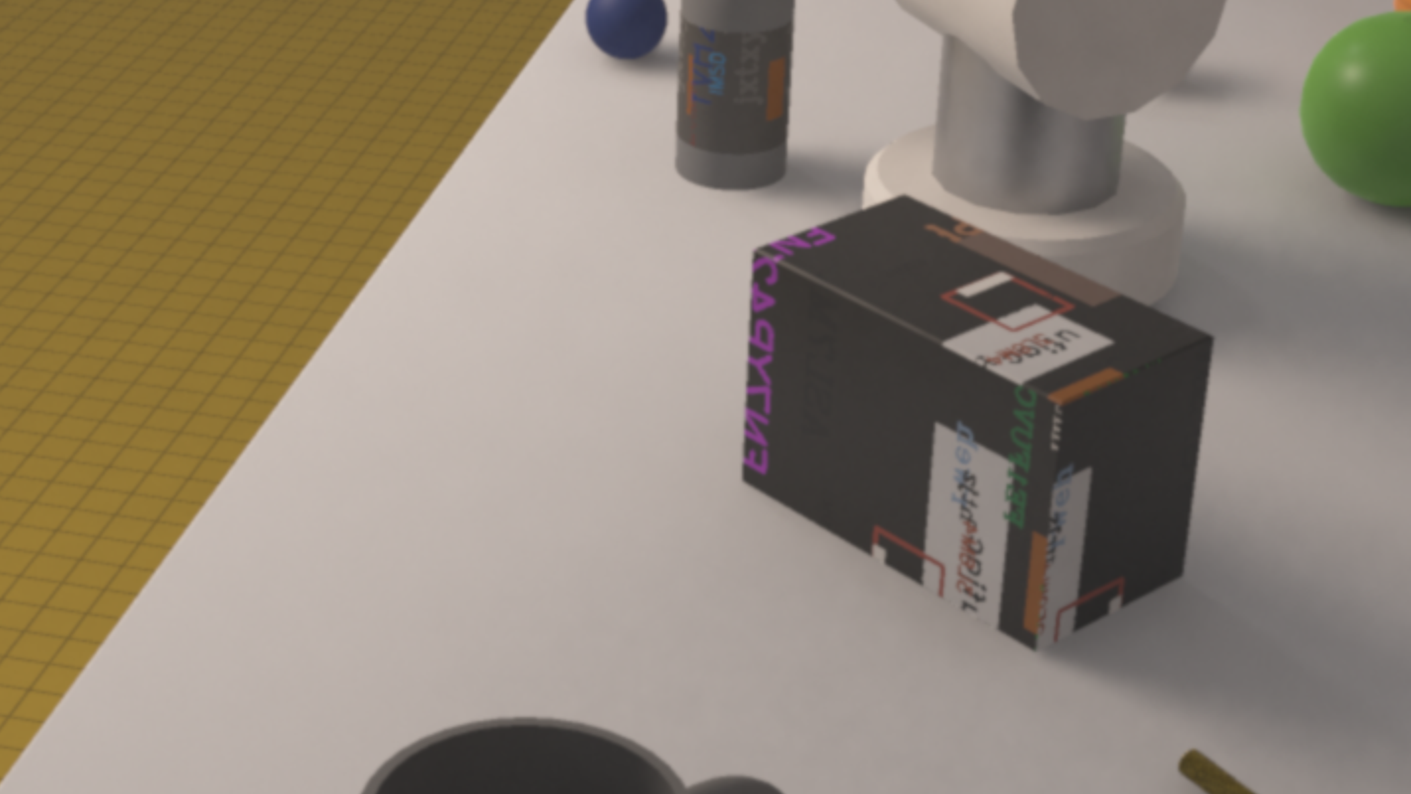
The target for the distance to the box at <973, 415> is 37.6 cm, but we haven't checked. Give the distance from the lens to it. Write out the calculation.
Actual size ≈ 14.2 cm
Opposite edges: (751, 321), (1188, 523)
Size in pixels = √((1188 - 751)² + (523 - 321)²) = 481 px
Focal length ≈ 2900 px
Depth = focal length × actual size / size in pixels = 2900 × 14.2 / 481 = 85.6 cm
